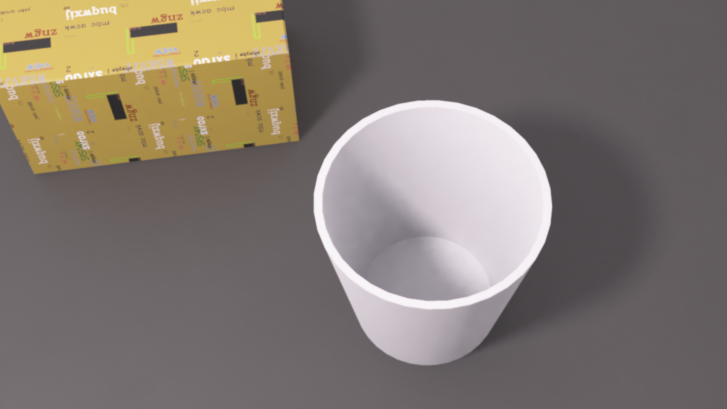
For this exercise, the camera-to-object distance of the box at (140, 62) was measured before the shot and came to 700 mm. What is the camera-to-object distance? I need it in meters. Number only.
0.7
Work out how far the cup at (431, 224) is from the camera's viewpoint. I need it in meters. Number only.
0.737
